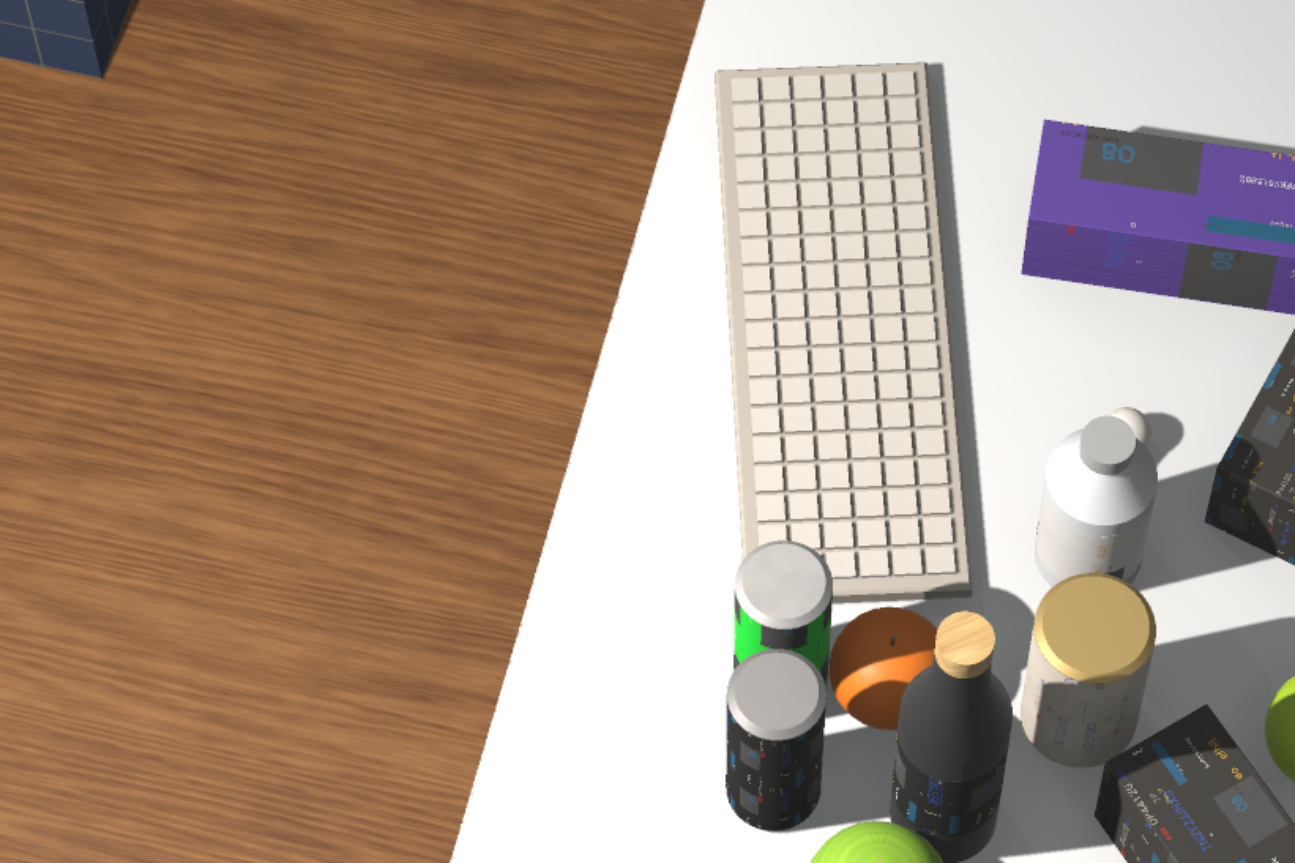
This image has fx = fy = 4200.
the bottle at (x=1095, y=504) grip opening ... 0.06 metres.
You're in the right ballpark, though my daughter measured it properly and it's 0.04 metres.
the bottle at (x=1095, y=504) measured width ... 0.04 metres.
